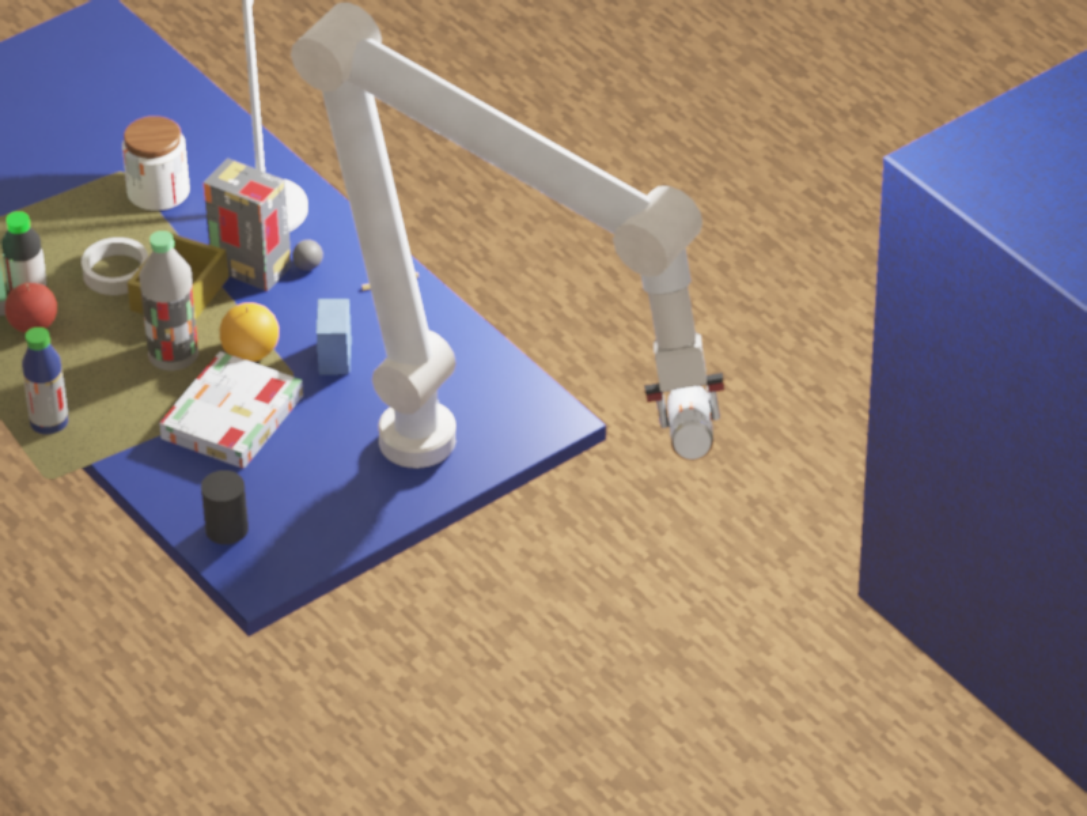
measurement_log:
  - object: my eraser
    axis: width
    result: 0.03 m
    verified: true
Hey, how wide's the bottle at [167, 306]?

Approximately 0.07 m

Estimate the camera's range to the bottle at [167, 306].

Approximately 5.26 m

